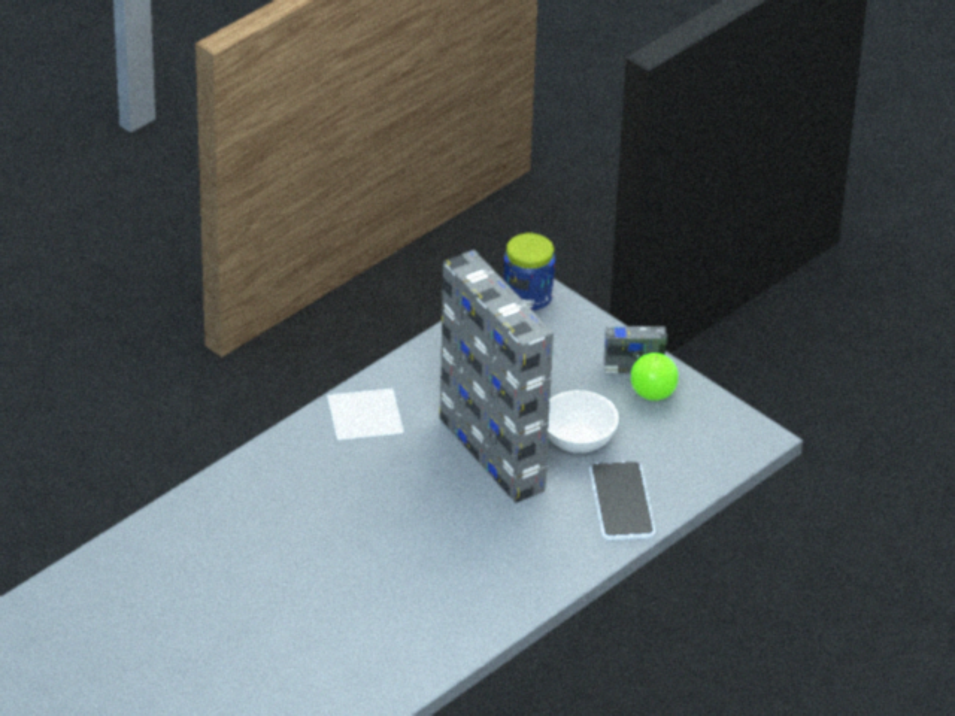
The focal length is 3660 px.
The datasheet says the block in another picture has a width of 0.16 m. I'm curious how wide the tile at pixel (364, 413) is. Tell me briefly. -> 0.1 m wide.
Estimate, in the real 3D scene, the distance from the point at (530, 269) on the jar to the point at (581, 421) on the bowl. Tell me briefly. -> About 0.28 m, straight-line.
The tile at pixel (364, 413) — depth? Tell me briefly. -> 5.47 m from the camera.
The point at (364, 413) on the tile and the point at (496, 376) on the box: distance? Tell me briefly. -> Somewhere around 0.3 m.
